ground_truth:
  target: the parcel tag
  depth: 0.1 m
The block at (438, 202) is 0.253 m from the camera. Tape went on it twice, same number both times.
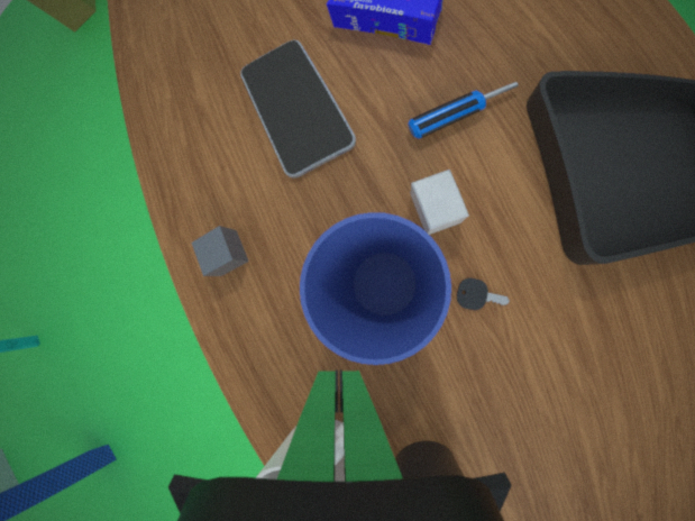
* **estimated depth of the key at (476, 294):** 0.281 m
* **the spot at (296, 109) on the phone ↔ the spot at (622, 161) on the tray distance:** 0.335 m
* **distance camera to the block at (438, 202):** 0.253 m
